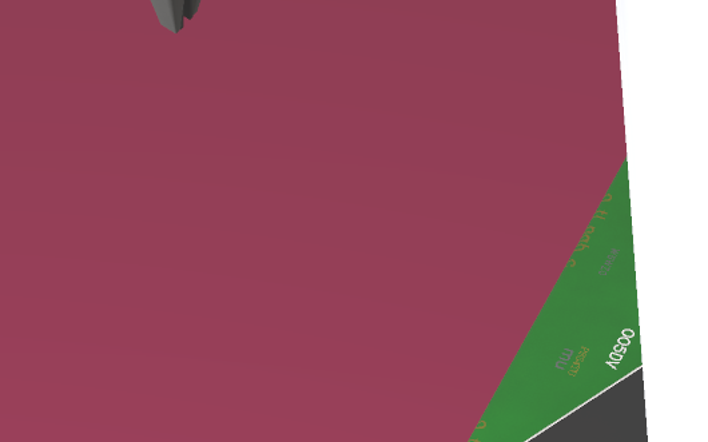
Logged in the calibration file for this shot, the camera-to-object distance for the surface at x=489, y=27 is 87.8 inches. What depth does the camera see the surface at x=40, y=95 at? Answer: about 86.5 inches
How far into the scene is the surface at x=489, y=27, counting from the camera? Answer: 87.8 inches
